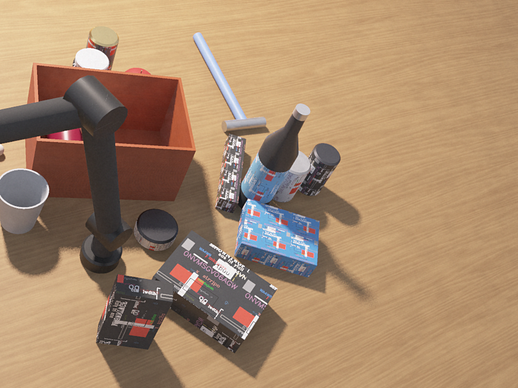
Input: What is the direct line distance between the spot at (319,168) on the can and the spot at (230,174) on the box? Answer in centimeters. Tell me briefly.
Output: Around 20 cm.
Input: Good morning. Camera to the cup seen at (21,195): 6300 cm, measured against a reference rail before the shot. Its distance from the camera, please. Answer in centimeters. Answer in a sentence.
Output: I think there's been a mix-up: it looks like 137 cm, not 6300 cm.
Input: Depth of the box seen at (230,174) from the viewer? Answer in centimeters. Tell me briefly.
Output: Close to 158 cm.
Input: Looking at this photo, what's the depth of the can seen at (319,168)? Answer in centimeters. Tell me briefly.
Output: Roughly 160 cm.
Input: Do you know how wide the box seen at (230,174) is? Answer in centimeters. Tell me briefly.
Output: Approximately 5 cm.
